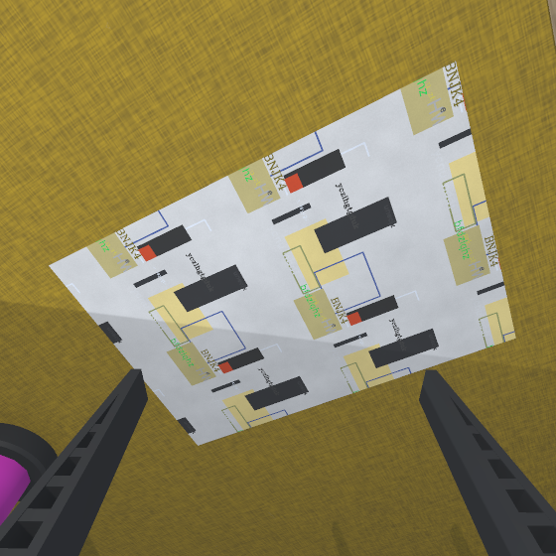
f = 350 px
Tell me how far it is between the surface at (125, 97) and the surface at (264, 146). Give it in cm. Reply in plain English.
I get 8.6 cm.
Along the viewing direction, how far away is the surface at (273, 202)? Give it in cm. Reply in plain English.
I'd estimate 23.3 cm.
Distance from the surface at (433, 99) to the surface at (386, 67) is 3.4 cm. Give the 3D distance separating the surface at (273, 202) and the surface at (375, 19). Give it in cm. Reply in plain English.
11.4 cm
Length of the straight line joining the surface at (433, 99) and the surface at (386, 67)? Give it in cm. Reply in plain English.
The answer is 3.4 cm.
